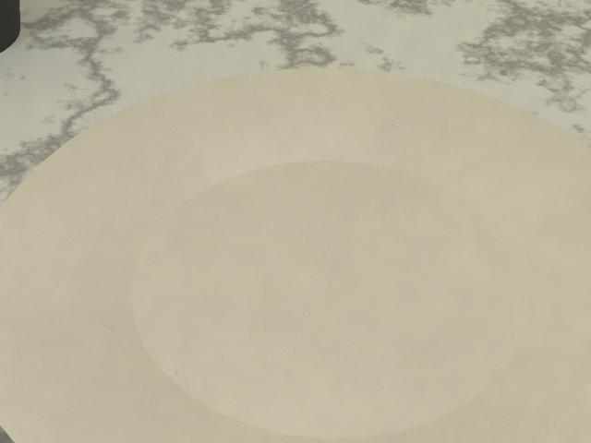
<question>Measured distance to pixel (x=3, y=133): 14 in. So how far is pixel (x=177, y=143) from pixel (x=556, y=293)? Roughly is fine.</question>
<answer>5 in.</answer>
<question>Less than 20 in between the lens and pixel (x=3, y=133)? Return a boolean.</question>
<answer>True</answer>
